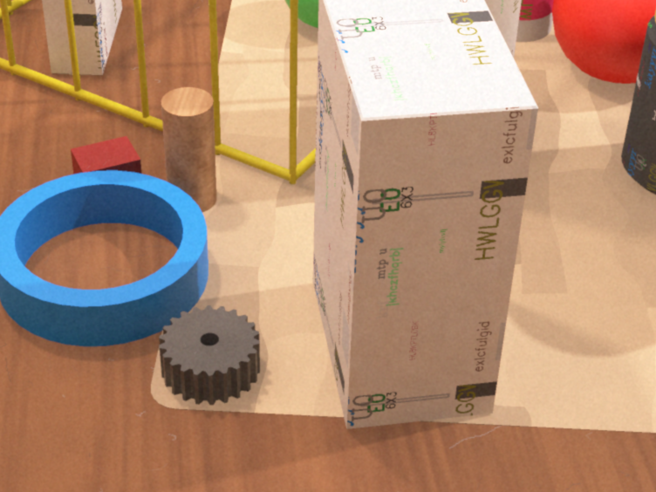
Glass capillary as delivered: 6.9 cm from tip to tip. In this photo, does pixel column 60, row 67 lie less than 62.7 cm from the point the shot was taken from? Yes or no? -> No
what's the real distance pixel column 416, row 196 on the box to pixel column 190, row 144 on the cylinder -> 18.6 cm
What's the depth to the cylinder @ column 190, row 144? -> 63.5 cm
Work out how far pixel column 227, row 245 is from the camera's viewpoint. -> 64.4 cm
